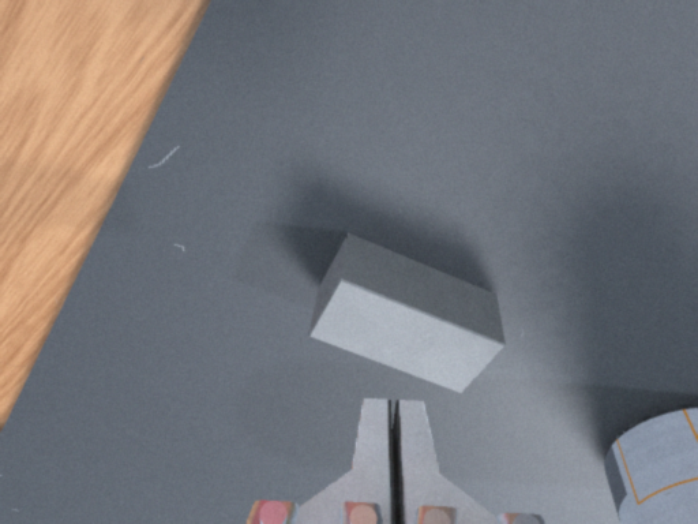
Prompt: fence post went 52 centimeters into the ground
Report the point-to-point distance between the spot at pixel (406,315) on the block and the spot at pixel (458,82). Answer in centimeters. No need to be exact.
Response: about 7 centimeters

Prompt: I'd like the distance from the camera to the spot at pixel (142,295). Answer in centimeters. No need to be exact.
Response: about 20 centimeters

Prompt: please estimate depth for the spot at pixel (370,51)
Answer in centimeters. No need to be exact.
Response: about 14 centimeters

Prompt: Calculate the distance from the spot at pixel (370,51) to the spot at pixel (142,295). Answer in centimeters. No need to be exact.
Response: about 12 centimeters

